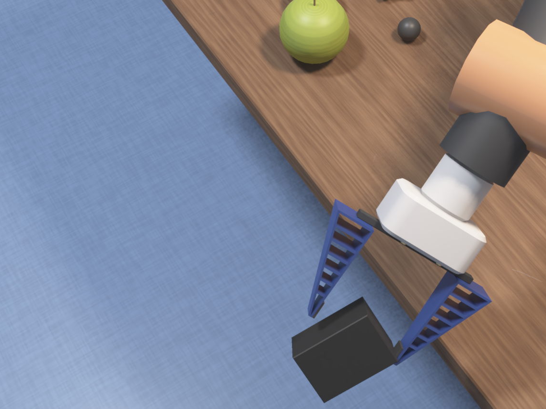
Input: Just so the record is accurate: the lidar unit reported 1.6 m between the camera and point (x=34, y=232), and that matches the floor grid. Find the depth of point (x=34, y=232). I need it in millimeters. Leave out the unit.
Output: 1600
